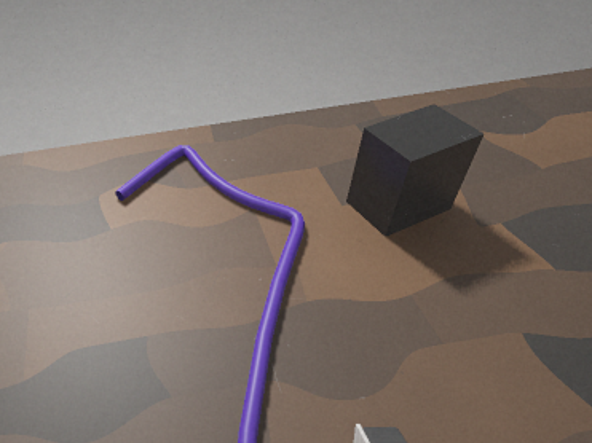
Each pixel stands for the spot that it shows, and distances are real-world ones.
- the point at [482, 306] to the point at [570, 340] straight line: 1 inch
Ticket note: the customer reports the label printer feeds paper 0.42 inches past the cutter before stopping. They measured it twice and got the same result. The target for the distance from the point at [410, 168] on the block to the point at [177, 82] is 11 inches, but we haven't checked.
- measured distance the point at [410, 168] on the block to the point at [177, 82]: 81 inches
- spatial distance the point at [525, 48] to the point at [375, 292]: 104 inches
